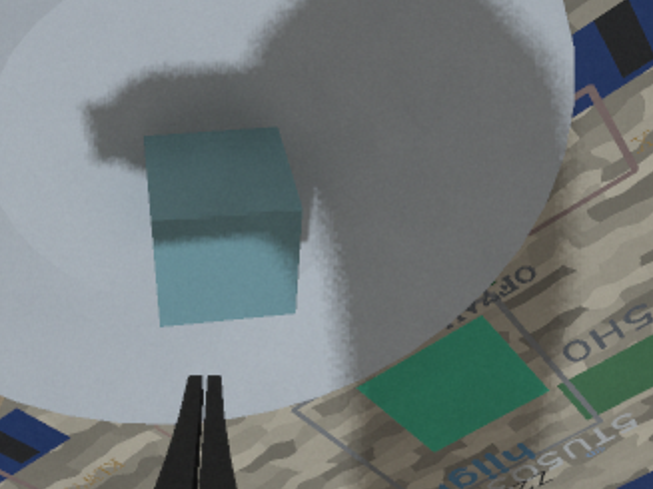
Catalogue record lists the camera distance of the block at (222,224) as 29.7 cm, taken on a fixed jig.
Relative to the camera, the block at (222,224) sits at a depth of 29.7 cm.
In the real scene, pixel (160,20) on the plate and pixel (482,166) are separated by 14.8 cm, point to point.
